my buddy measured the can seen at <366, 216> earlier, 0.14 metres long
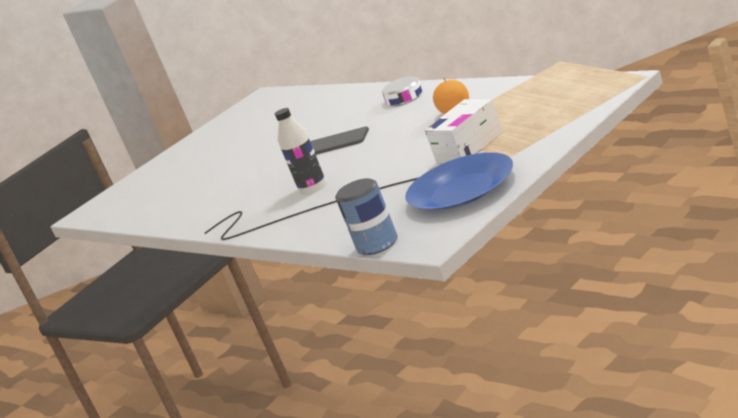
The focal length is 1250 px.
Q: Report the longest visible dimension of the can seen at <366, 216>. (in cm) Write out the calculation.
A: True span ≈ 14.0 cm, as given
No estimate is needed, so the answer is 14.0 cm.
